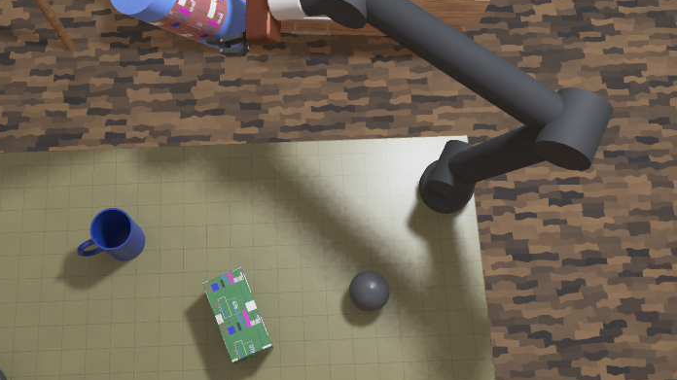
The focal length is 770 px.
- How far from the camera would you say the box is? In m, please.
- 1.2 m
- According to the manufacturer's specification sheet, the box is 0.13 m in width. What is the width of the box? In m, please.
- 0.13 m
